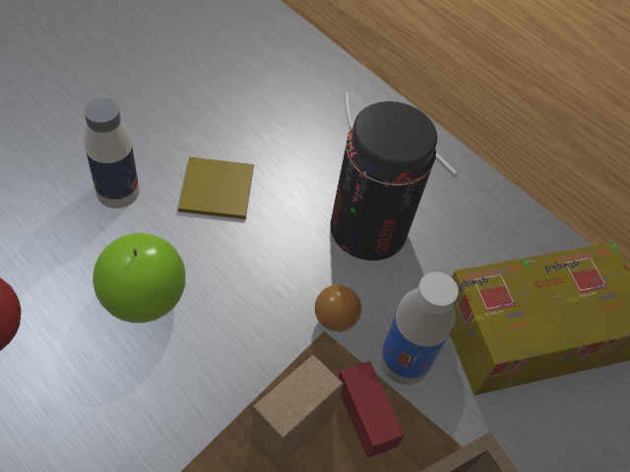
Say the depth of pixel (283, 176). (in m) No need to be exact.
0.77
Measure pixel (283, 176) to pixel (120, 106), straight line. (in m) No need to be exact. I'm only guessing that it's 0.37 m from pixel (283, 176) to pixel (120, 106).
0.2
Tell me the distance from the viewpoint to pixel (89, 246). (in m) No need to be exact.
0.7
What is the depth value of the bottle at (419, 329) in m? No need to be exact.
0.57
